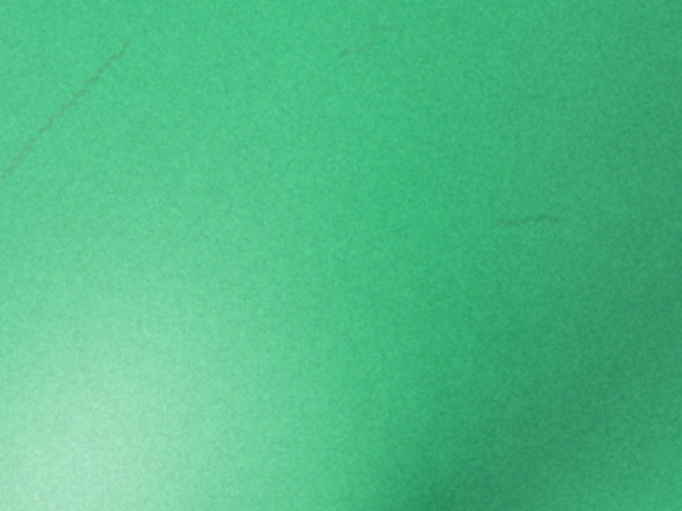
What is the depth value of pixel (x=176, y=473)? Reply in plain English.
Along the camera's viewing axis, pixel (x=176, y=473) is 10.3 cm out.
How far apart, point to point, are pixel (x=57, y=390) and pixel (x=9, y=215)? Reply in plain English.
As the crow flies, pixel (x=57, y=390) to pixel (x=9, y=215) is 2.4 cm.
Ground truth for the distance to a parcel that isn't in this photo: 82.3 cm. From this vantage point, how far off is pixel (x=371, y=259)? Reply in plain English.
The camera sees pixel (x=371, y=259) at a depth of 8.7 cm.
